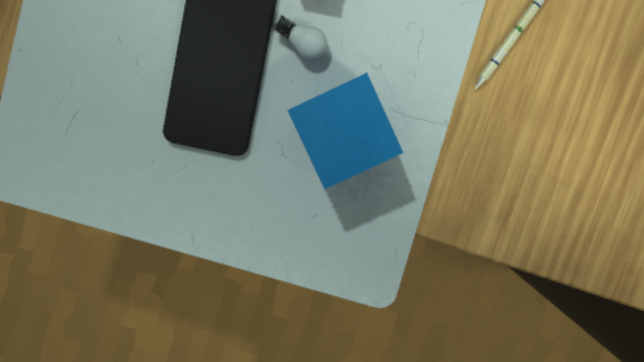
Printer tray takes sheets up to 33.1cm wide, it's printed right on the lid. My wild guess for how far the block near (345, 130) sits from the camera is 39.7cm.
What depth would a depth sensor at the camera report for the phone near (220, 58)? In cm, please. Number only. 44.4
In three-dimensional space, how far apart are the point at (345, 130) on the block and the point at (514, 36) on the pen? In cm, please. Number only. 15.9
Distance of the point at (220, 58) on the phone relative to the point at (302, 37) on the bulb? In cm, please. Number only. 6.8
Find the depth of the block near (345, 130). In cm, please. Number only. 39
